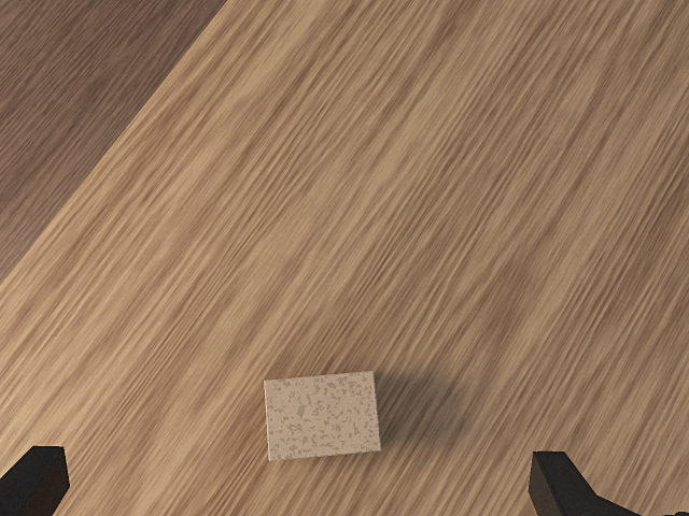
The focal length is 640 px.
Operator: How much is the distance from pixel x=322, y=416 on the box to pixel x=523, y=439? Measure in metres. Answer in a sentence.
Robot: It comes to 0.149 m.
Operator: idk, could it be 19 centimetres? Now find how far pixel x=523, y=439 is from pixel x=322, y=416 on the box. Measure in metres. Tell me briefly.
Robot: Around 0.149 m.
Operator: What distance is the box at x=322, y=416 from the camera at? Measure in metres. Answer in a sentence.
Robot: Its depth is about 0.417 m.
